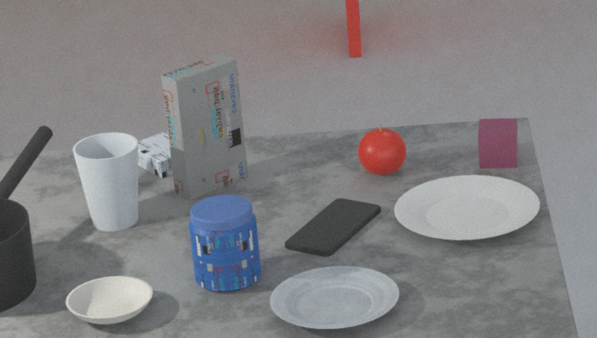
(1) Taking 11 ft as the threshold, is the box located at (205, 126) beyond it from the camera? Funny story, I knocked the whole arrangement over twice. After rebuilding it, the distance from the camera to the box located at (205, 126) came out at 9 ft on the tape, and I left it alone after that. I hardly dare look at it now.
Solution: Nope.
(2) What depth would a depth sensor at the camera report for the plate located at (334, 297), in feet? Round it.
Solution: 8 ft.
